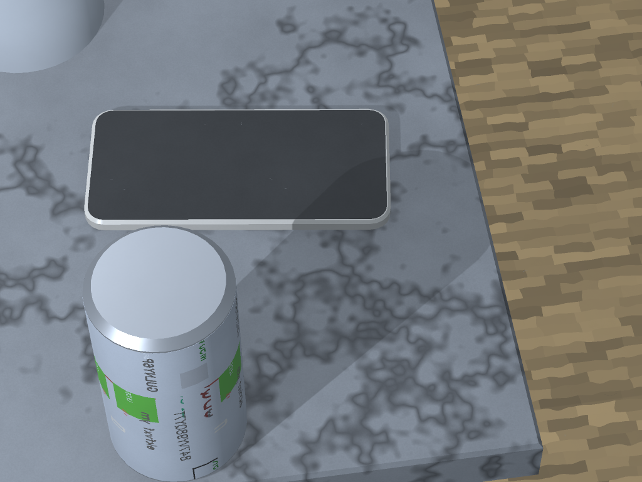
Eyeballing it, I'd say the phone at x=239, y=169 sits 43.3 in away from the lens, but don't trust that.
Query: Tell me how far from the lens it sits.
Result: 38 in
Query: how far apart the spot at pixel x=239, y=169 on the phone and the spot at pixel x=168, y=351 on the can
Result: 8.4 in
